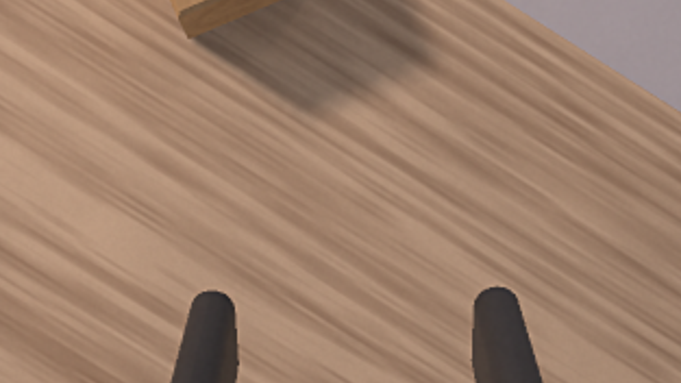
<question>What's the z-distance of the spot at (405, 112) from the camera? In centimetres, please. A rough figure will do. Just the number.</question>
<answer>28</answer>
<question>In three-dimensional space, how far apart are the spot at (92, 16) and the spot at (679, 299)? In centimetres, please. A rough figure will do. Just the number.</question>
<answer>17</answer>
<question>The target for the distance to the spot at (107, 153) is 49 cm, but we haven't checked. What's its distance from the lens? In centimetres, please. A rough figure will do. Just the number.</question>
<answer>28</answer>
